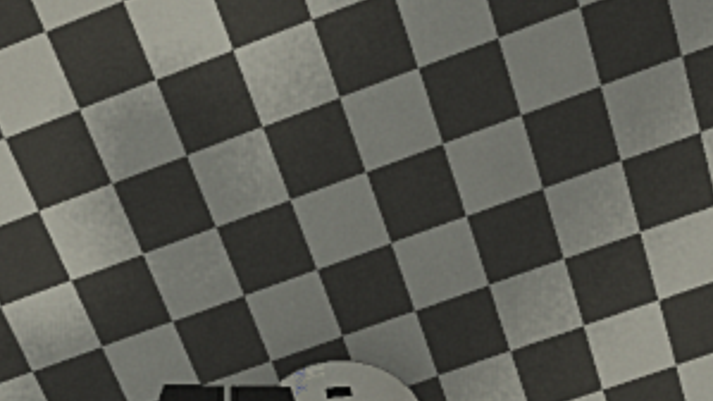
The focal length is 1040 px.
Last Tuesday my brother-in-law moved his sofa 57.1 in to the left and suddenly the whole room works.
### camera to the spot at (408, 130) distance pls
The camera is 11.2 in from the spot at (408, 130).

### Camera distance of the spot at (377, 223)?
Roughly 11.5 in.

